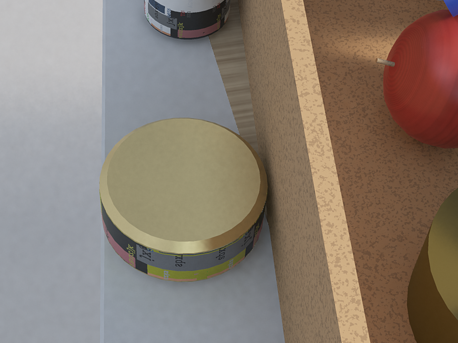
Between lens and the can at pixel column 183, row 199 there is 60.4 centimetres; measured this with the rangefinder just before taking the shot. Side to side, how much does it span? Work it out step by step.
Distance from the camera = 60.4 cm (from the question)
Opposite edges: (100, 199), (266, 199)
Span in pixels = 266 - 100 = 166 px
Focal length ≈ 970 px
Real span = distance from the camera * span in pixels / focal length = 60.4 * 166 / 970 = 10.3 cm
